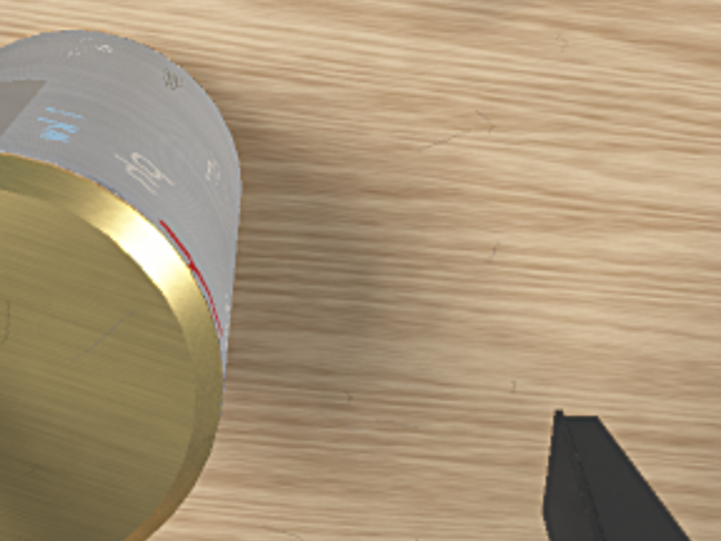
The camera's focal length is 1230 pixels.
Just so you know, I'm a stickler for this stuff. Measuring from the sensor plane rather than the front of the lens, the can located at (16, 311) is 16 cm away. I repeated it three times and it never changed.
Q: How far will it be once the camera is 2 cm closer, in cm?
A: 14
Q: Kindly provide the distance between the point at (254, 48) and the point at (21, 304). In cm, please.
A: 10.3
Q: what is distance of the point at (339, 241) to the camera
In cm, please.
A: 26.3
